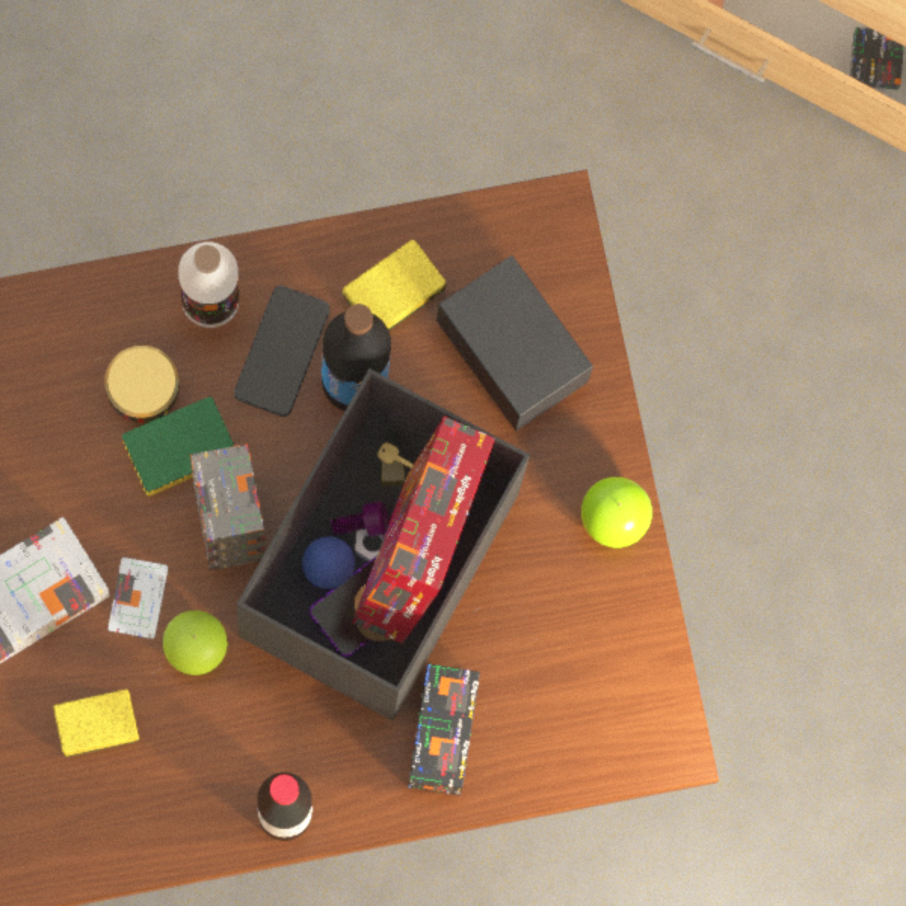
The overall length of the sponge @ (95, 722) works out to 0.3 feet.
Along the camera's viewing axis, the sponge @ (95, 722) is 14.2 feet out.
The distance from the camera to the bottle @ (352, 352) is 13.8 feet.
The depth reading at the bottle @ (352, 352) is 13.8 feet.
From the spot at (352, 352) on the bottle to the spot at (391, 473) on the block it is 0.7 feet.
